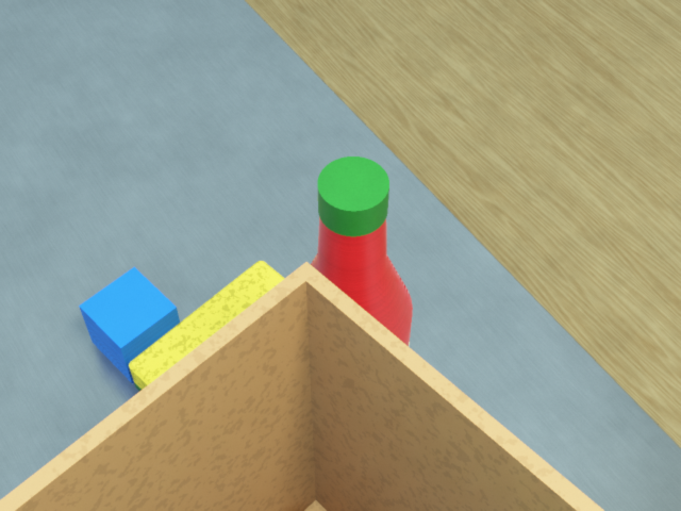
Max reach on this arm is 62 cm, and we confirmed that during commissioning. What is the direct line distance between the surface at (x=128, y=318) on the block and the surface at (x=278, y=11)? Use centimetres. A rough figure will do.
Just about 174 cm.
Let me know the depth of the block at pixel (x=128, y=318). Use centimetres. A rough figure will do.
61 cm or so.
